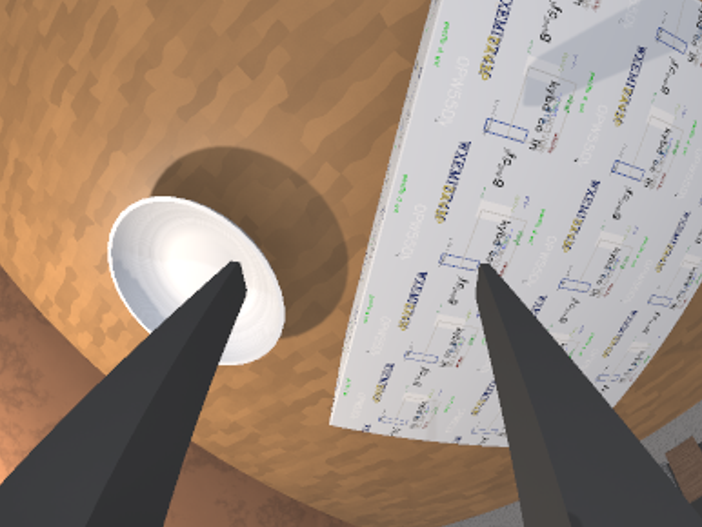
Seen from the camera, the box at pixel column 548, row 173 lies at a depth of 12.6 cm.
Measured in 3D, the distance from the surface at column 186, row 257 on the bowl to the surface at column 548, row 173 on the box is 22.9 cm.
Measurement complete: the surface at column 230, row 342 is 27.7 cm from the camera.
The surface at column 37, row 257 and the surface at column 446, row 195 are 37.2 cm apart.
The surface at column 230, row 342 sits 27.7 cm from the camera.
